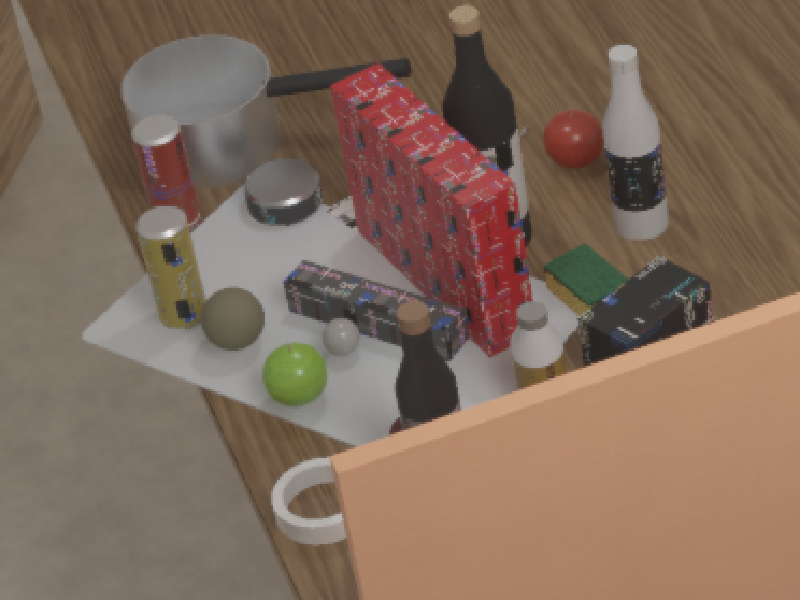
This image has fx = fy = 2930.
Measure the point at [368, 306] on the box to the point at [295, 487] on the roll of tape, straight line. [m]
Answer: 0.24 meters
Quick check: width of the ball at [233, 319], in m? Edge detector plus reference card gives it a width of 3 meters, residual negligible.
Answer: That 3 meters doesn't fit this picture. I'd estimate 0.06 meters.
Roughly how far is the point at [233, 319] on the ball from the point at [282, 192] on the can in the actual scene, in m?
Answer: 0.23 meters
